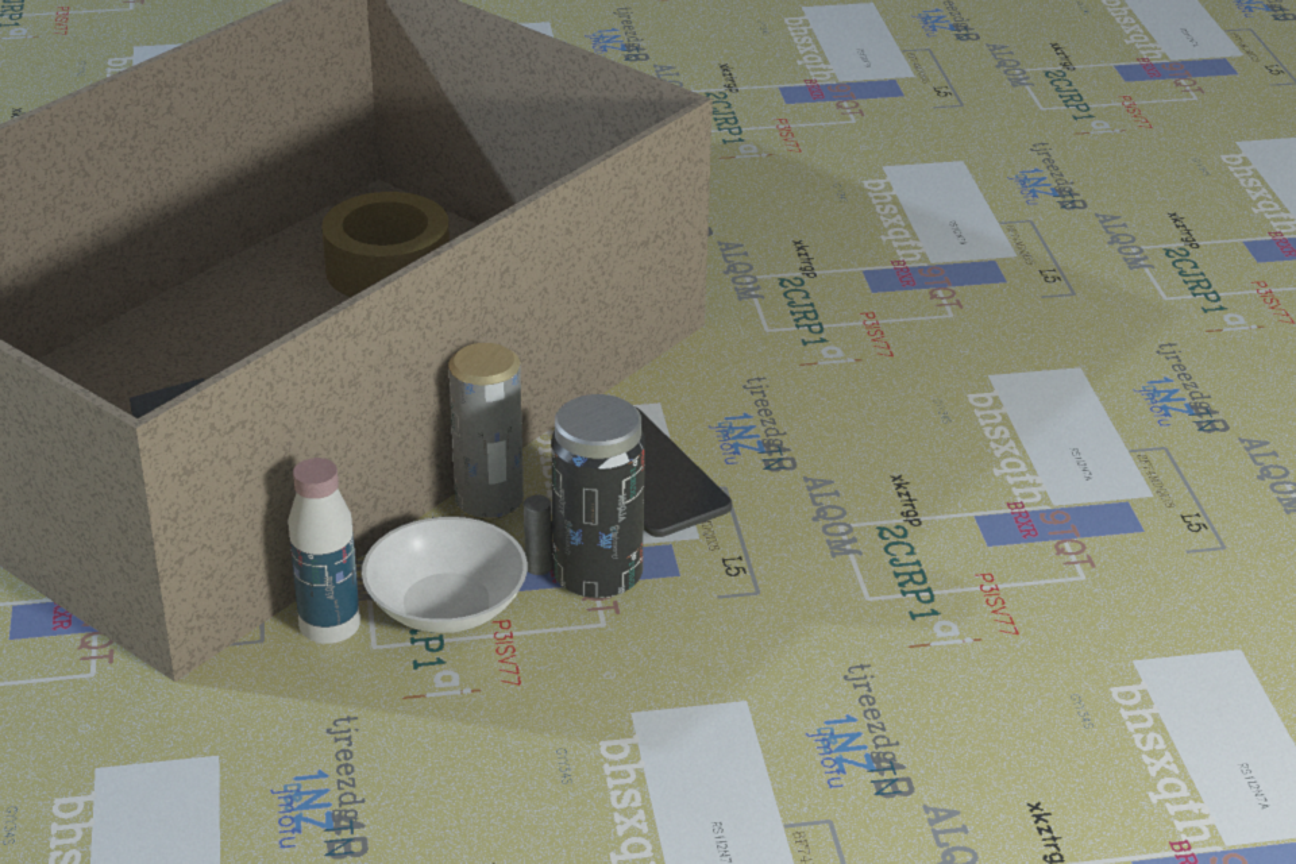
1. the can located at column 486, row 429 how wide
0.05m
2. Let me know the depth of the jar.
1.56m
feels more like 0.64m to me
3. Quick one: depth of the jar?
1.56m
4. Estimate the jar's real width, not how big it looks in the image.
0.06m
